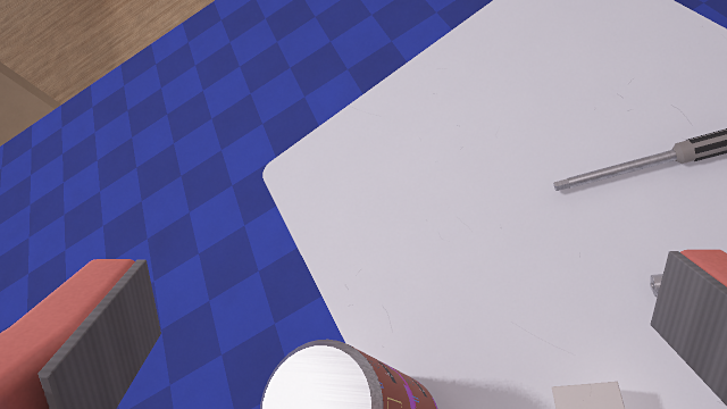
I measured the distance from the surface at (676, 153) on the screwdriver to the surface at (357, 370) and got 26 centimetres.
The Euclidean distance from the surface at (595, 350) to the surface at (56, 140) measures 68.4 centimetres.
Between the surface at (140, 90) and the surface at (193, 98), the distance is 10.4 centimetres.
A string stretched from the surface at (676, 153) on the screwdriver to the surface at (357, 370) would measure 26 centimetres.
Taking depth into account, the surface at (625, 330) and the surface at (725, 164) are 13.3 centimetres apart.
